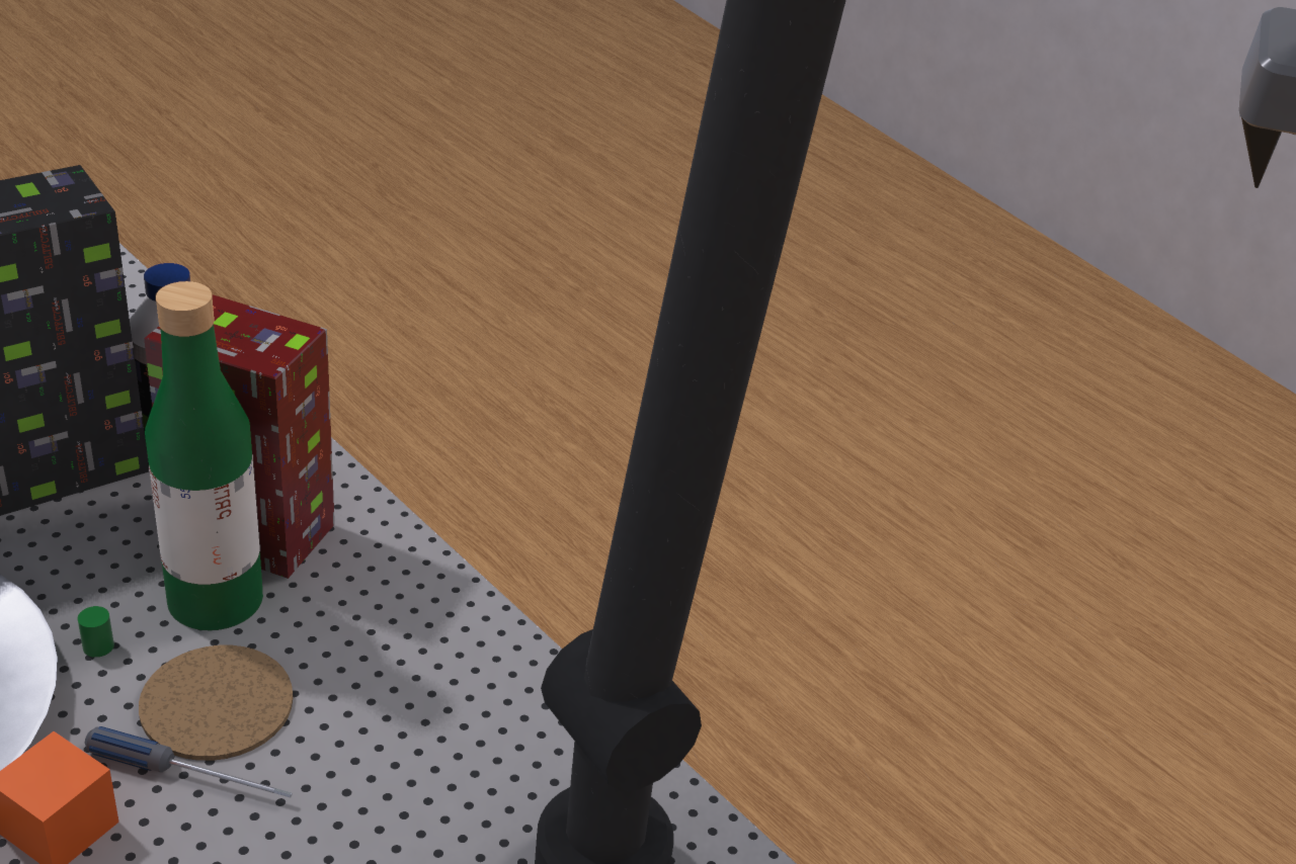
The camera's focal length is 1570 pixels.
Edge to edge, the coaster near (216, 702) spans 8.9cm.
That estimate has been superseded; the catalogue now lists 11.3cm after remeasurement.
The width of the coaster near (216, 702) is 11.3cm.
